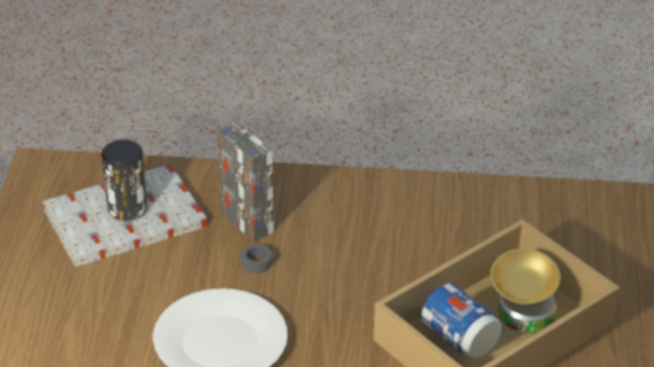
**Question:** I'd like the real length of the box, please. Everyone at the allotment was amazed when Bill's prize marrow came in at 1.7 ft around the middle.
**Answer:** 0.6 ft.

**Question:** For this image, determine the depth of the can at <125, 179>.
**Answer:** 7.8 ft.

